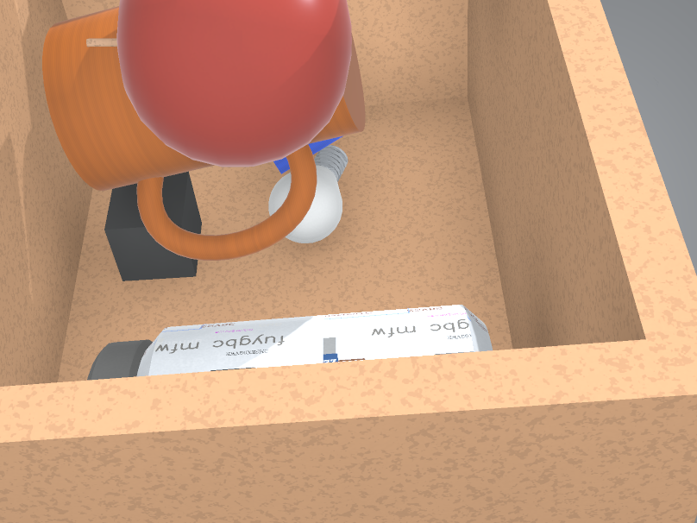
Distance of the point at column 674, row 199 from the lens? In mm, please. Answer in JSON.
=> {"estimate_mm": 451}
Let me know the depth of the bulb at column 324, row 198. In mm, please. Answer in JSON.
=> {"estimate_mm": 426}
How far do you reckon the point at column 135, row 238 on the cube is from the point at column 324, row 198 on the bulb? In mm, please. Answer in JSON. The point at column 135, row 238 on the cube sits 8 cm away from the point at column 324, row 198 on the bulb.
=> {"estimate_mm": 80}
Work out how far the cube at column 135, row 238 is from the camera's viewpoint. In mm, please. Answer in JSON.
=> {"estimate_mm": 435}
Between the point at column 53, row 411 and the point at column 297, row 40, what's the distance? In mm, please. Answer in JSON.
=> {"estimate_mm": 146}
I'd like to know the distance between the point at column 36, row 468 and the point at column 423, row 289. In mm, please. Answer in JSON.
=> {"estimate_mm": 255}
